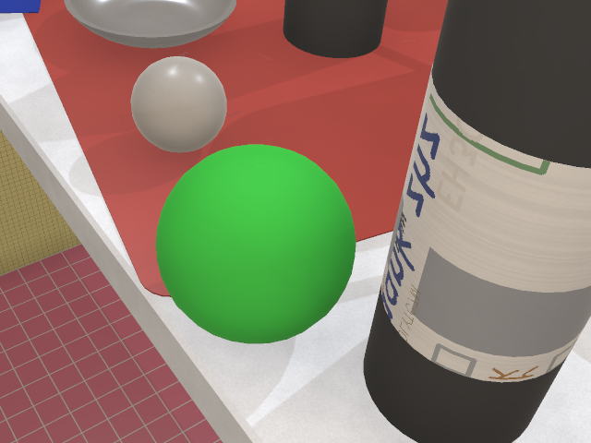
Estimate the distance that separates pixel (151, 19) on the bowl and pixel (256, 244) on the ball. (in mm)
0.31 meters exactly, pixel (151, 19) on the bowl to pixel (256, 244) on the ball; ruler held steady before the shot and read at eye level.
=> 310 mm
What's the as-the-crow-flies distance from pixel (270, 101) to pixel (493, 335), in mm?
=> 260 mm
